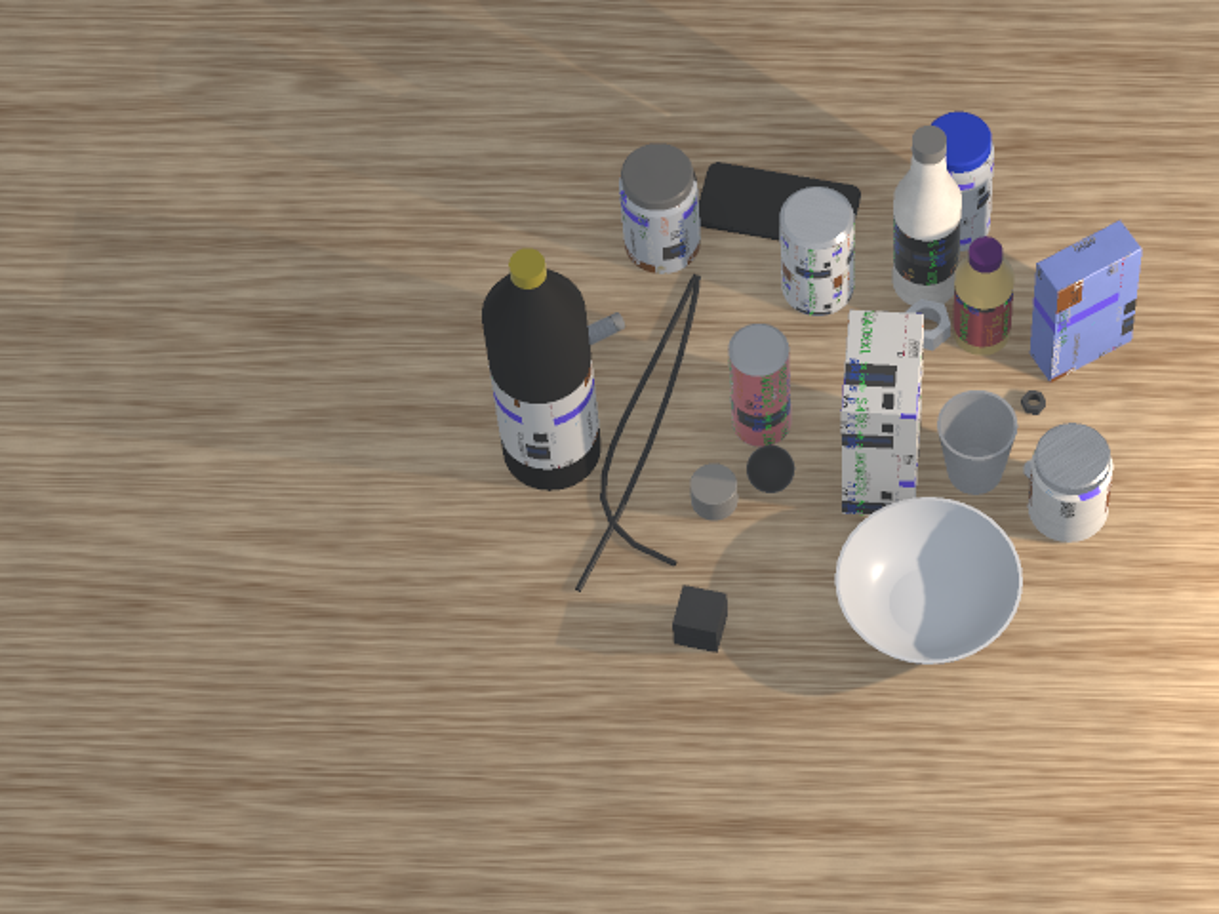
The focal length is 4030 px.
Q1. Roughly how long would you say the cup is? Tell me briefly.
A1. Roughly 0.09 m at its longest.

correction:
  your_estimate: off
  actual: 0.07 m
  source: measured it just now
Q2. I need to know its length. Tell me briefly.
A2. 0.07 m.

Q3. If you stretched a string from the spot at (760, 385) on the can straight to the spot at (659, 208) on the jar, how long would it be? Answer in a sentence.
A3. It comes to 0.16 m.

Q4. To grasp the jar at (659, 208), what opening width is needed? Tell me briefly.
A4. 0.05 m wide.

